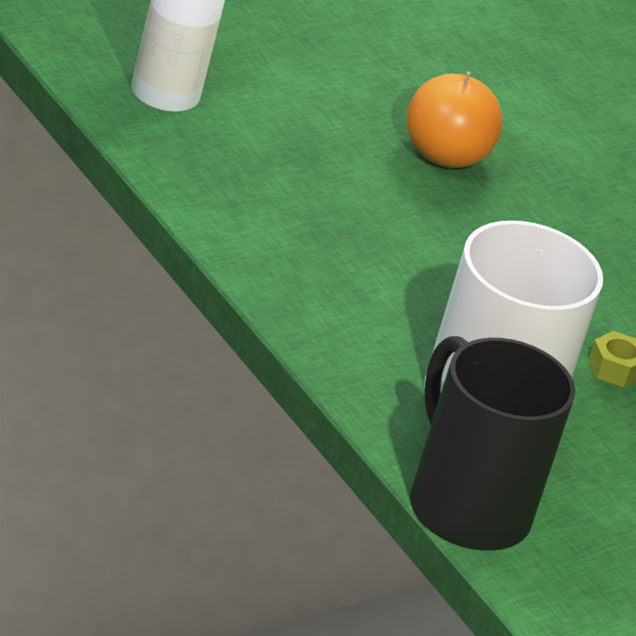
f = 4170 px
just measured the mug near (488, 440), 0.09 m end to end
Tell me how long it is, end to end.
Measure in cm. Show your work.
Physical size ≈ 9.0 cm (your figure)
So the length is 9.0 cm.
